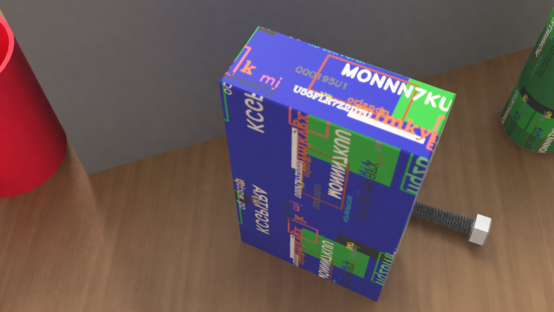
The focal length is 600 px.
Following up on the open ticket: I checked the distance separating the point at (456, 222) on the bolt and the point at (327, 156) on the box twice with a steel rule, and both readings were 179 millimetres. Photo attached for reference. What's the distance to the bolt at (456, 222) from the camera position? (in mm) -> 440
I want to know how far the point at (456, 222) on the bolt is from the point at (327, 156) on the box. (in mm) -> 179
